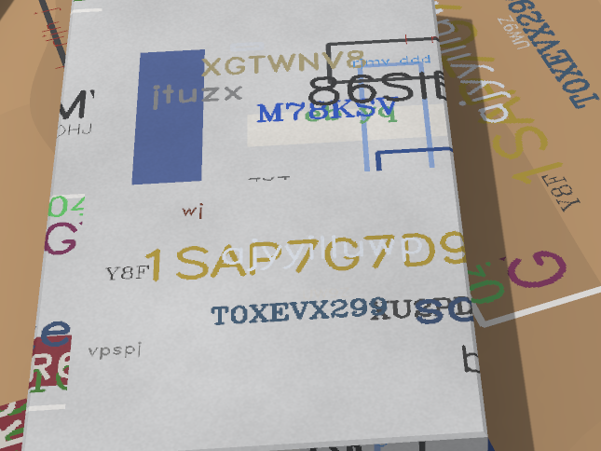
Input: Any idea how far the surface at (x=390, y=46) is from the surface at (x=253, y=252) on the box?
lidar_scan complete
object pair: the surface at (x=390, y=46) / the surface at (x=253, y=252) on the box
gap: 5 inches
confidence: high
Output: 5 inches
